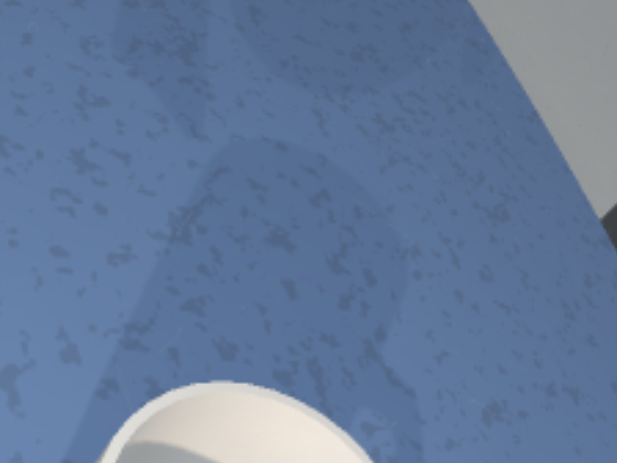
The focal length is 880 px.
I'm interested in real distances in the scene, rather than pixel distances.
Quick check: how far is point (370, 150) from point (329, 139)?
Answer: About 30mm.
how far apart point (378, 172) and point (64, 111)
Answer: About 194mm.
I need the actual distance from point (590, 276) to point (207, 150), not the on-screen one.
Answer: About 286mm.
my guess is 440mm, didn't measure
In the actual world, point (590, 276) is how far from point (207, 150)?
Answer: About 286mm.
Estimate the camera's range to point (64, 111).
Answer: About 422mm.
